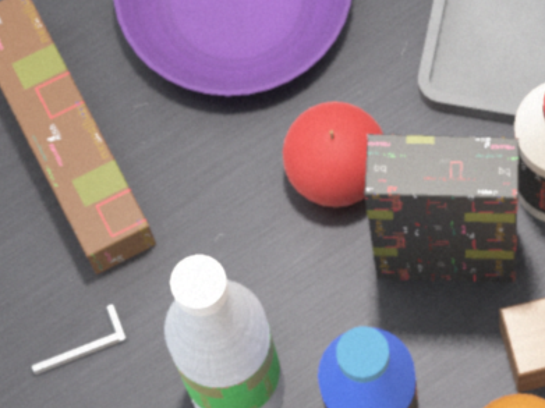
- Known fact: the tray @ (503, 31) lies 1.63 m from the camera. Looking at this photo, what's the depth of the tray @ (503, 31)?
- 1.63 m
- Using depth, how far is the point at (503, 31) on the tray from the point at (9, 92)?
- 0.33 m
